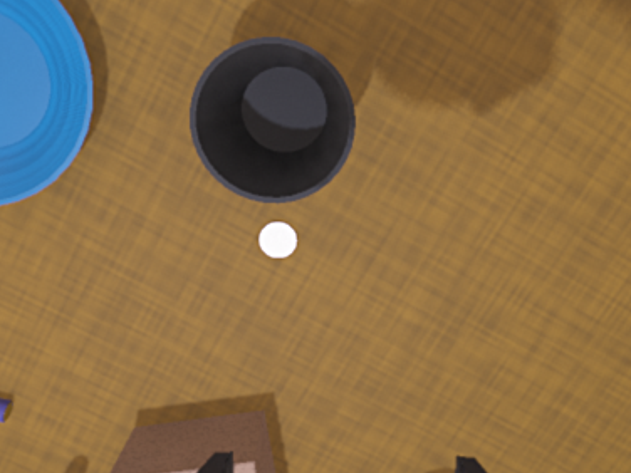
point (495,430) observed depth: 17.3 in
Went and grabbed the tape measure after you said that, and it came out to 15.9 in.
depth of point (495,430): 15.9 in
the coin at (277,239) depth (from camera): 14.6 in
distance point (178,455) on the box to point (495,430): 7.8 in
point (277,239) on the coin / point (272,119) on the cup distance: 2.7 in
